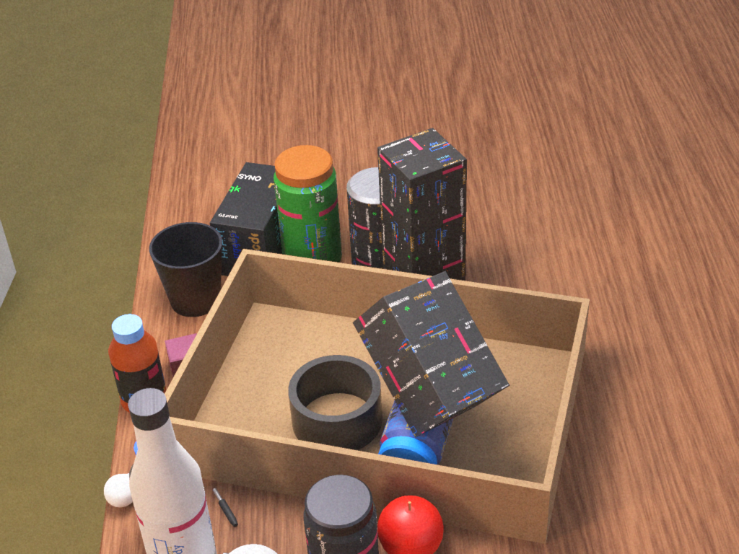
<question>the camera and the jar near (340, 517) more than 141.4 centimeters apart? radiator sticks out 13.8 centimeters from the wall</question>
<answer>no</answer>
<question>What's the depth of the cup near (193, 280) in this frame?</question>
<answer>134.7 centimeters</answer>
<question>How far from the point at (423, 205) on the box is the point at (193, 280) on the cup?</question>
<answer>26.9 centimeters</answer>
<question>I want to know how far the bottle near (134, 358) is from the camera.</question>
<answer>123.3 centimeters</answer>
